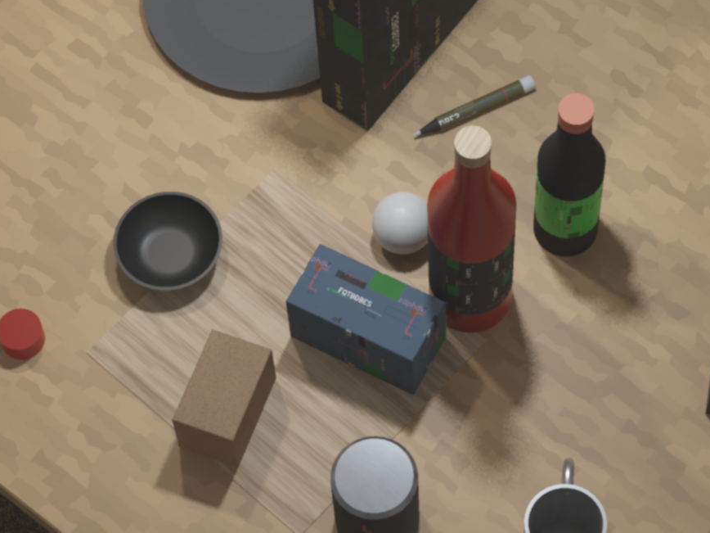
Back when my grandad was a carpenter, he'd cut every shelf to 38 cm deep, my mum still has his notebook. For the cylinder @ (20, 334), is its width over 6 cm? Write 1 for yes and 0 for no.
0

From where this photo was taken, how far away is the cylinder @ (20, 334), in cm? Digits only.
236

